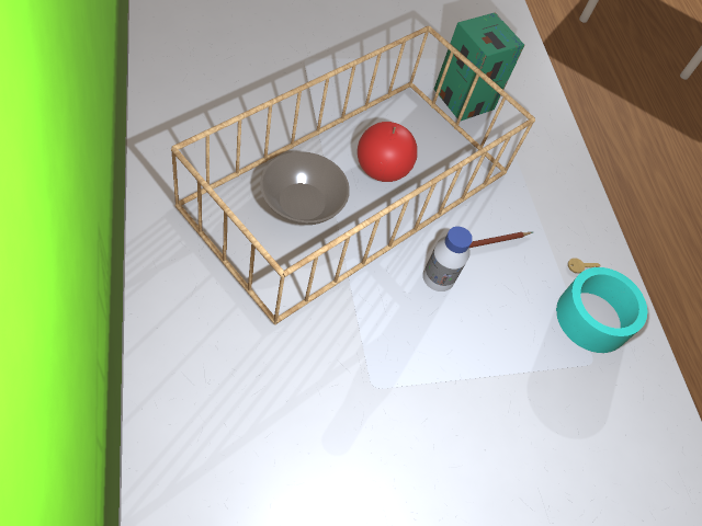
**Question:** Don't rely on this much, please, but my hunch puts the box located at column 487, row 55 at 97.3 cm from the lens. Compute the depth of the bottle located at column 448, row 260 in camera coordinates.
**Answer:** 83.6 cm

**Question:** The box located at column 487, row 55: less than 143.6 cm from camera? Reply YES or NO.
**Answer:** YES

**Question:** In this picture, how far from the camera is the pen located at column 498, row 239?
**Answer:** 94.3 cm

